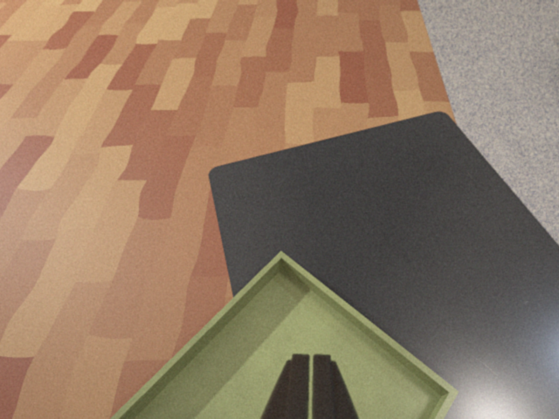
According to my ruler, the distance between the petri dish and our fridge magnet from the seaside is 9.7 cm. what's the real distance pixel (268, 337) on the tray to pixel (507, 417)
approx 15.1 cm
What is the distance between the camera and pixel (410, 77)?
Close to 38.4 cm.
